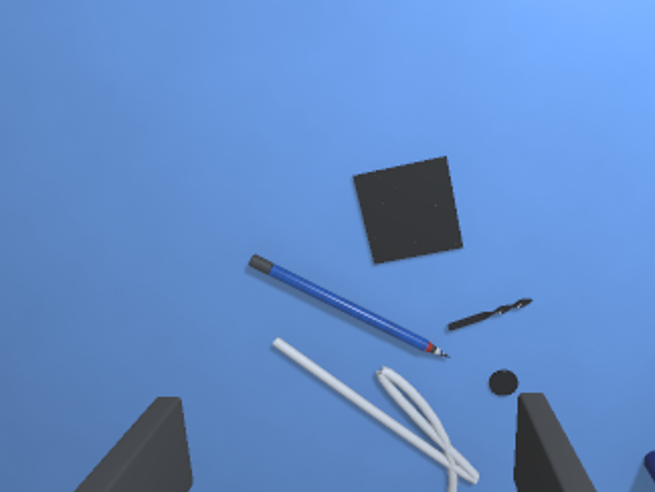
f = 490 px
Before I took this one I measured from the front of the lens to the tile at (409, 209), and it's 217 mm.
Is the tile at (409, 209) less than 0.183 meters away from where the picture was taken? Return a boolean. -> false
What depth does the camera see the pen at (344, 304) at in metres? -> 0.233 meters.
